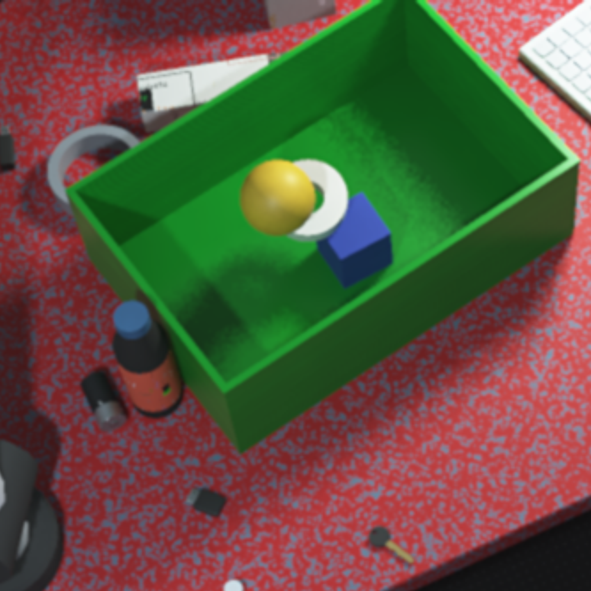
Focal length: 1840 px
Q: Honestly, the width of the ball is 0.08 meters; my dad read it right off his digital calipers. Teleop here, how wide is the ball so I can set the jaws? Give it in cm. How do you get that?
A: True span ≈ 8.0 cm (given)
No estimate is needed, so the answer is 8.0 cm.
